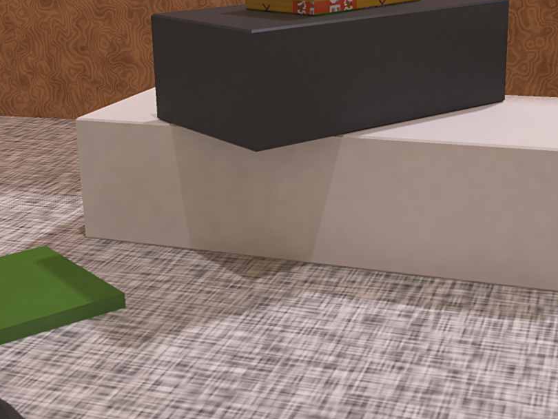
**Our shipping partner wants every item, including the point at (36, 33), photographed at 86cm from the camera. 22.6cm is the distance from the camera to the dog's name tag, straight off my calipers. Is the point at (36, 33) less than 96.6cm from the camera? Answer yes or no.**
Yes

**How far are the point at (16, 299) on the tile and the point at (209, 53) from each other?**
My estimate is 11cm.

